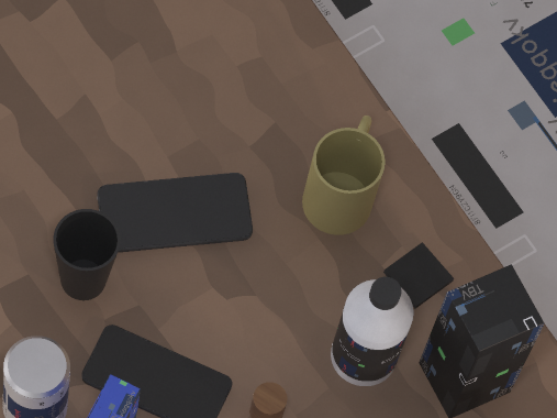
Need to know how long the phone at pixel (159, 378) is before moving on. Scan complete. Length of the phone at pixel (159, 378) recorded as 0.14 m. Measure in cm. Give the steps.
Real span ≈ 14.0 cm, as given
So the length is 14.0 cm.
